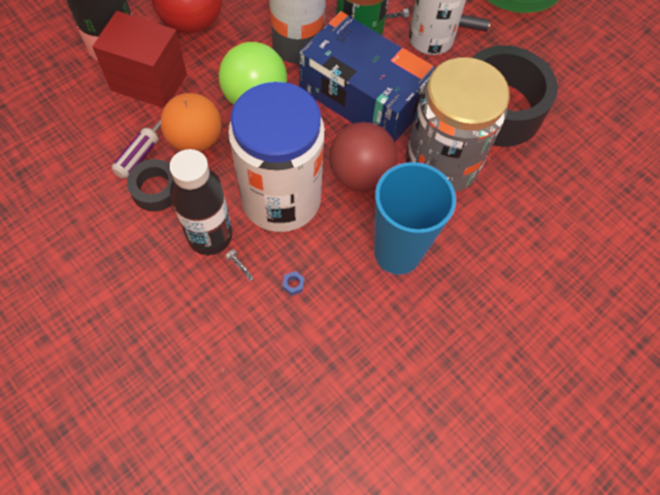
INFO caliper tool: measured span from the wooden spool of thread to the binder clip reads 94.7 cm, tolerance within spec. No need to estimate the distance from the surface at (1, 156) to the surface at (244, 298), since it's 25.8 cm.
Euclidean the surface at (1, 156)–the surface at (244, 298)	25.8 cm
